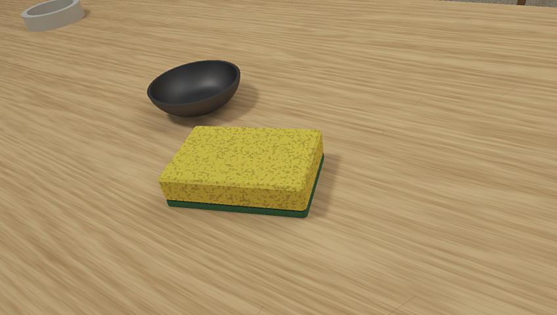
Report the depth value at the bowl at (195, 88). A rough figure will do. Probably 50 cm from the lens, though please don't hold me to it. 45 cm.
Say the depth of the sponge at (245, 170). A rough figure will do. 30 cm.
